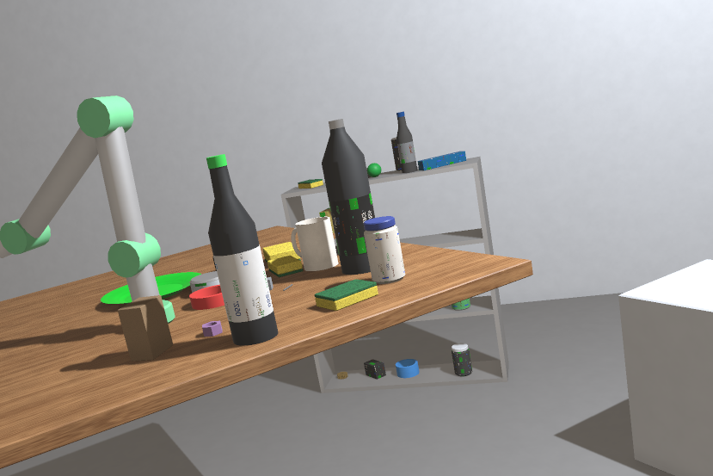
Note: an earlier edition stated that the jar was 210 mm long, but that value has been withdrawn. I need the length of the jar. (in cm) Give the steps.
Distance from the camera ≈ 130.9 cm
Edge pixels: (378, 217), (389, 282)
Size in the image = √((389 − 378)² + (282 − 217)²) = 66 px
Focal length ≈ 710 px
Physical size = distance from the camera × size in the image / focal length = 130.9 × 66 / 710 = 12.2 cm
